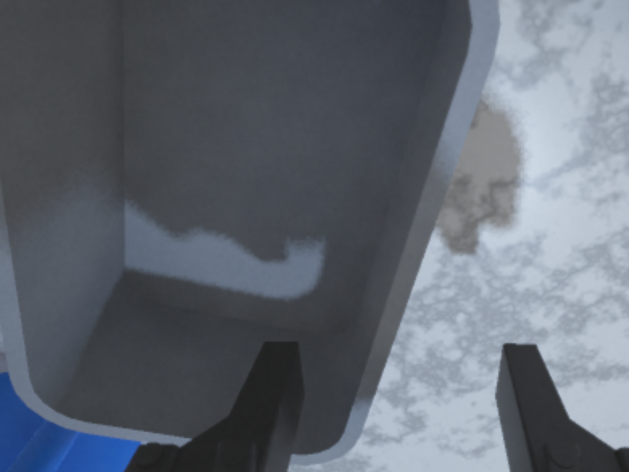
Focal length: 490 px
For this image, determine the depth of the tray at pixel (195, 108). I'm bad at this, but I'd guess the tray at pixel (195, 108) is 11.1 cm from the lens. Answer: 13.6 cm
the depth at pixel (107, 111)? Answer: 13.2 cm
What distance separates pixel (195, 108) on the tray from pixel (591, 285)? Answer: 13.1 cm
